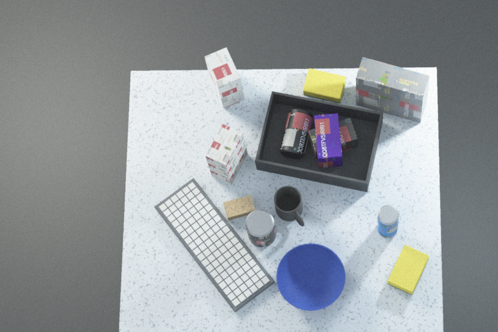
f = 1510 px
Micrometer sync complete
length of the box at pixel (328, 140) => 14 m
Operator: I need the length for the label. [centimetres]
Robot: 14 m can't be right. It looks like about 14 cm.
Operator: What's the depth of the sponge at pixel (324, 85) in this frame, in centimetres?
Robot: 404 cm
